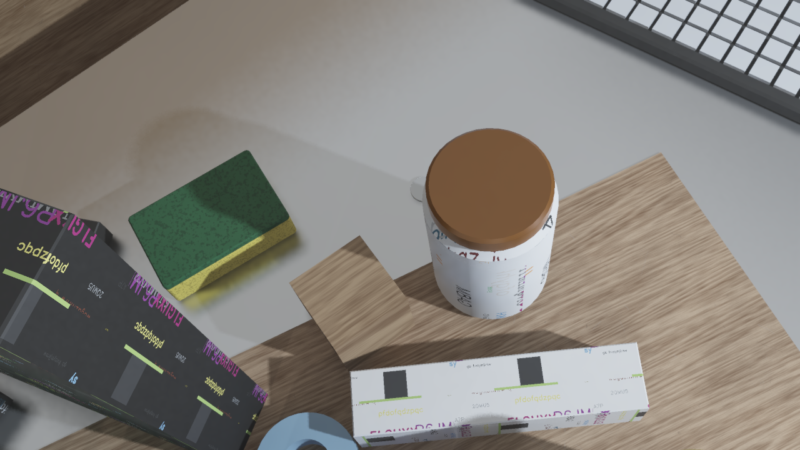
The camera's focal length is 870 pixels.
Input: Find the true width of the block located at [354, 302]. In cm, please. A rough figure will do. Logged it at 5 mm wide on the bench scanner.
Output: About 5 centimetres, going by the photo. Is 5 mm a typo?
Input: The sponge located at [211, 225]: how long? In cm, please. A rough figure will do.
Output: 10 centimetres
